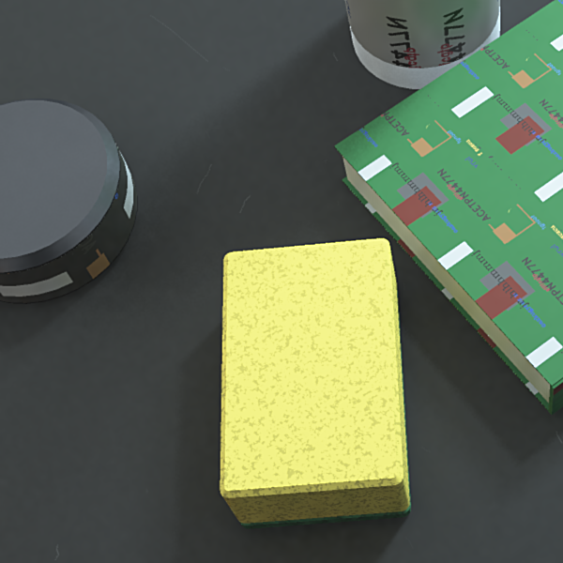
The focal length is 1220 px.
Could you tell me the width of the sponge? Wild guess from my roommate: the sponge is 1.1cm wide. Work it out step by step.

Depth ~ 43.9 cm
Endpoints: (222, 389), (402, 378)
Span in pixels = sqrt((402 - 222)**2 + (389 - 378)**2) = 180 px
Actual span = depth * span in pixels / focal length = 43.9 * 180 / 1220 = 6.5 cm
